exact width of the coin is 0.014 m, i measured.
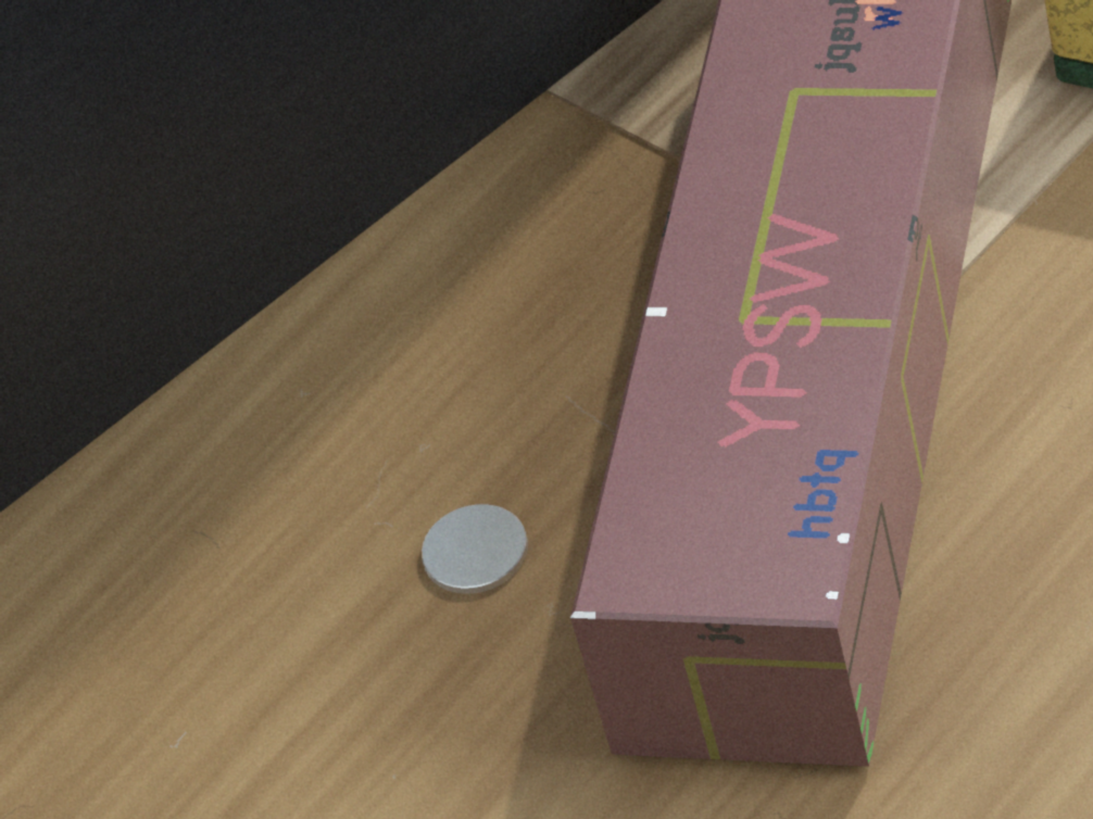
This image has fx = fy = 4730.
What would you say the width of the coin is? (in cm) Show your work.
Physical span ~ 1.4 cm (from the question)
Answer: 1.4 cm
